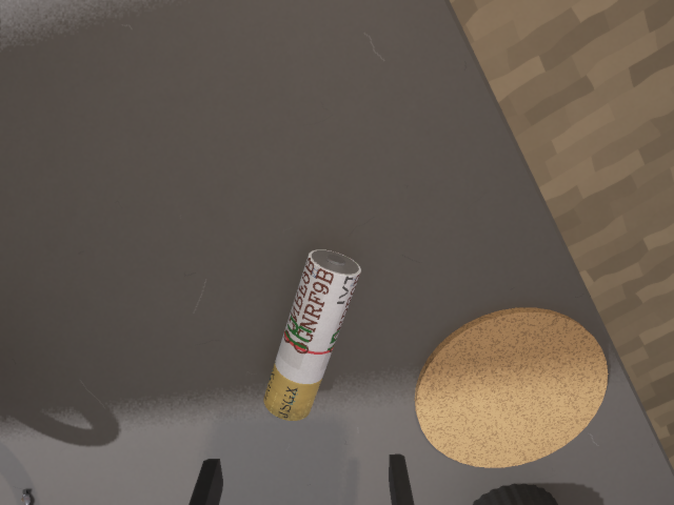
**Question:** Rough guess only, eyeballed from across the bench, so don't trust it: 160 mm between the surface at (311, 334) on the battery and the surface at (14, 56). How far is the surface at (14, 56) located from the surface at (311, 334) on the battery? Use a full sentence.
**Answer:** The straight-line distance between the surface at (311, 334) on the battery and the surface at (14, 56) is 138 mm.

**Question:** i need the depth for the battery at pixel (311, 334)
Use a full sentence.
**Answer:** The distance from the camera to the battery at pixel (311, 334) is 182 mm.

